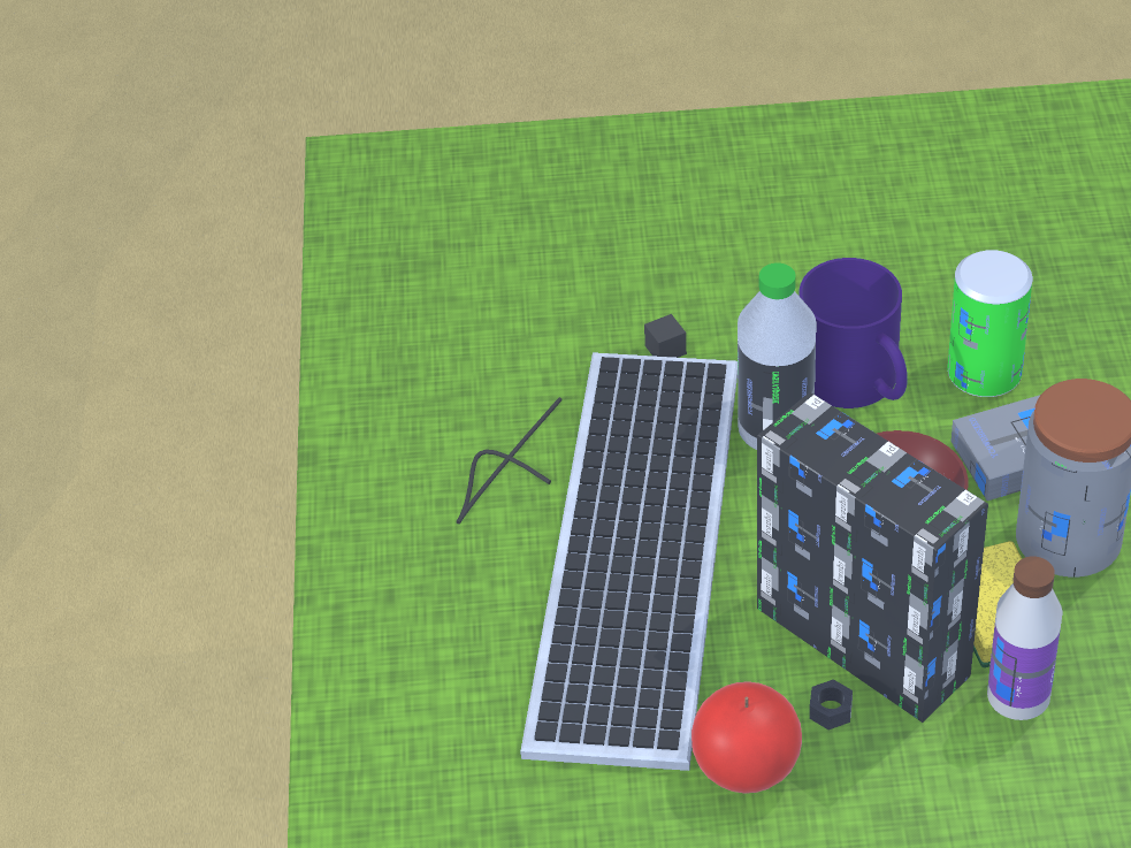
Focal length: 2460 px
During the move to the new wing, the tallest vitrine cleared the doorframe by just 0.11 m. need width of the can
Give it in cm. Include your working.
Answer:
Depth ≈ 211.1 cm
Edges: (952, 319), (1026, 327)
Size in pixels = √((1026 - 952)² + (327 - 319)²) = 74 px
Actual size = depth · size in pixels / focal length = 211.1 · 74 / 2460 = 6.4 cm
